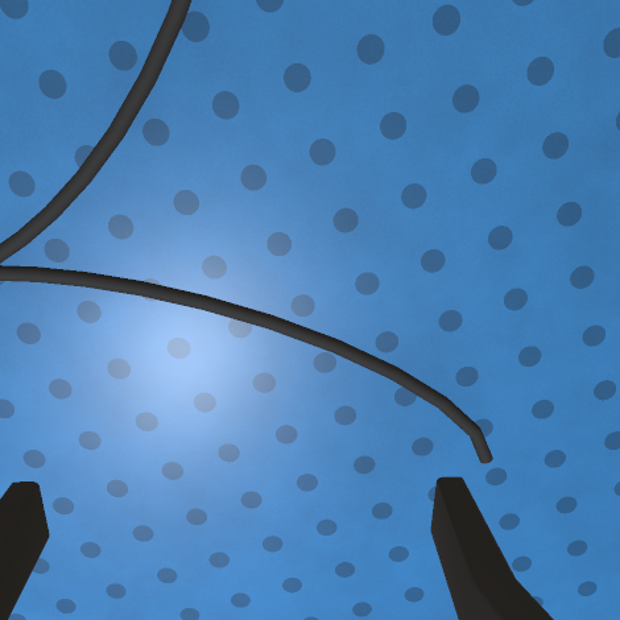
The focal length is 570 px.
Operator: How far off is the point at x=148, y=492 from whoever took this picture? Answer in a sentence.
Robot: It's about 25.7 centimeters away.
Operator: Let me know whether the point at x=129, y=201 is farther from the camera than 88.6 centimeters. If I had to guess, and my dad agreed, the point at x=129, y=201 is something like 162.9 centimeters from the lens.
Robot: no
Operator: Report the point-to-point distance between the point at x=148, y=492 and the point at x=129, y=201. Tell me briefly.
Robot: 13 centimeters or so.
